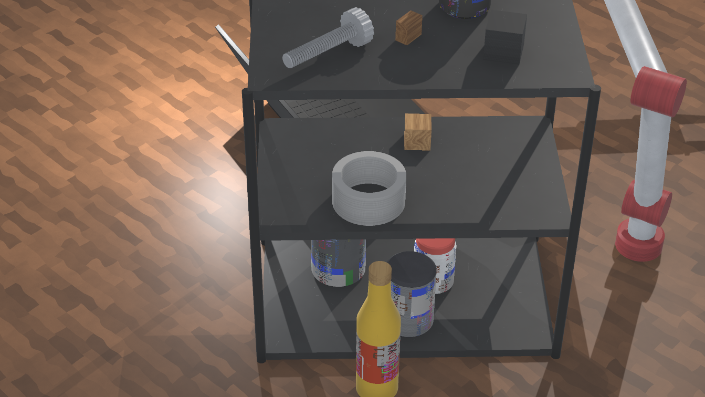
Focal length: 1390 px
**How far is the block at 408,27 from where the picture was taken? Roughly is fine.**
Roughly 1.8 m.

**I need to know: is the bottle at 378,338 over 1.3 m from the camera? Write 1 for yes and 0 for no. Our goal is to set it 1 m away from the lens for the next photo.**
1

